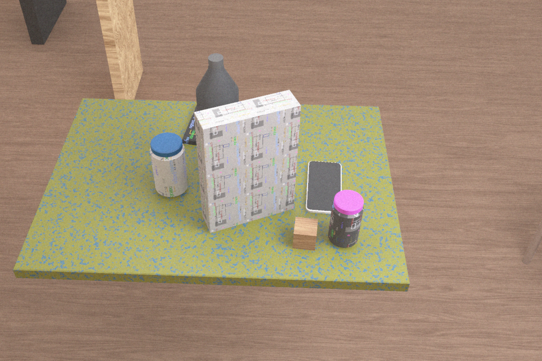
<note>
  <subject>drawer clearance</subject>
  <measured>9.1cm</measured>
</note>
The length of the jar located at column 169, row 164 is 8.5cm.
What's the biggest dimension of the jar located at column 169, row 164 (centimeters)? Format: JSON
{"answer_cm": 8.5}

